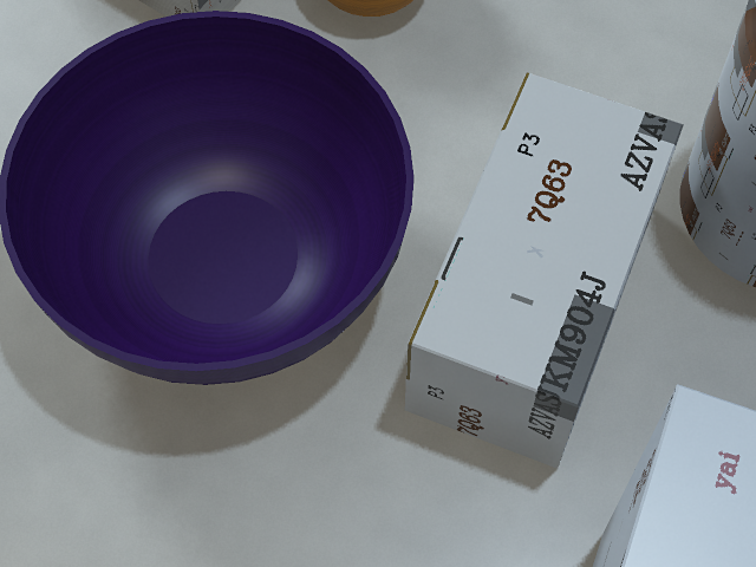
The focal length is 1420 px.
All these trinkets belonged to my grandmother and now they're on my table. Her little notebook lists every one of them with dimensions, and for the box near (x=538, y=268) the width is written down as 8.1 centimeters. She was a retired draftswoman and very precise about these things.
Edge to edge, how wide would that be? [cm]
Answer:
8.1
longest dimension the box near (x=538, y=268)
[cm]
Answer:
17.8
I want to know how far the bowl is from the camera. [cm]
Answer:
76.4
